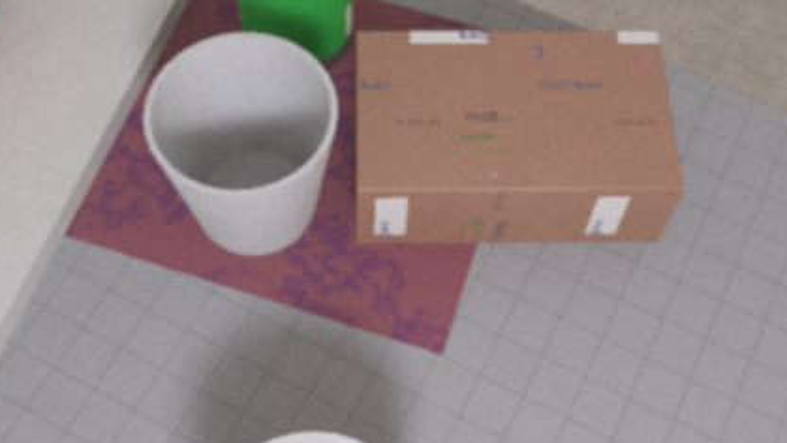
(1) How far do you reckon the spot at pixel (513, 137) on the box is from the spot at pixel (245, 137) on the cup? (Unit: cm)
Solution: 14.7
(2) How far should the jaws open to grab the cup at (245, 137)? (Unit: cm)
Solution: 8.9
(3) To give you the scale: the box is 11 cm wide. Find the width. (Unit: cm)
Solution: 11
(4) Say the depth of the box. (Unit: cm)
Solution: 57.4
